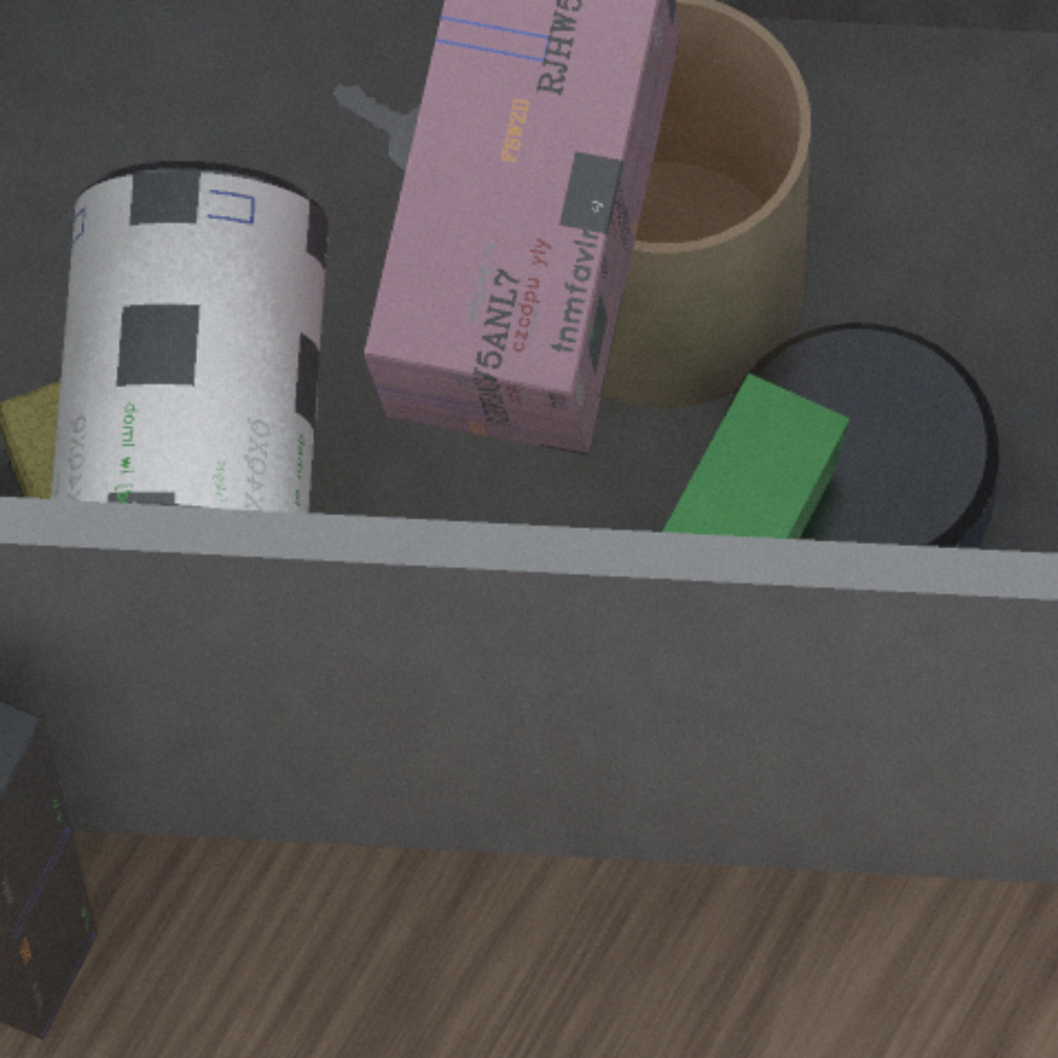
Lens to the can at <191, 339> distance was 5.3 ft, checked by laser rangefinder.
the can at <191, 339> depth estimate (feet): 5.3
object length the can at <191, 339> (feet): 0.3
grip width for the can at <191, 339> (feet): 0.2
